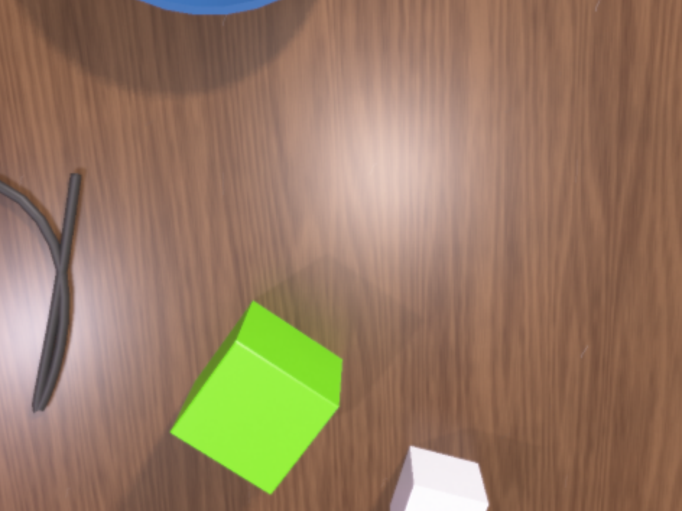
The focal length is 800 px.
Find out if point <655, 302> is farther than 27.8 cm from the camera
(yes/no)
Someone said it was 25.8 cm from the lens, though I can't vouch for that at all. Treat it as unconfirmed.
yes
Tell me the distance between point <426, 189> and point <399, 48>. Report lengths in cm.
6.1 cm
